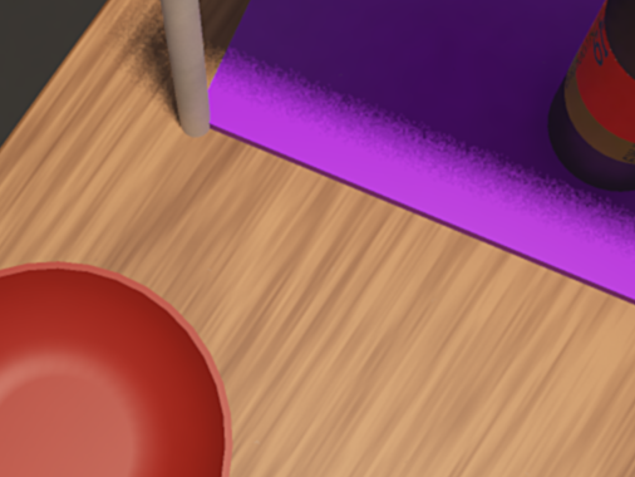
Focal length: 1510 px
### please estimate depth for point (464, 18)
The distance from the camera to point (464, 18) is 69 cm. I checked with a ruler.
69 cm

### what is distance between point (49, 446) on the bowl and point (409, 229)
about 18.4 cm

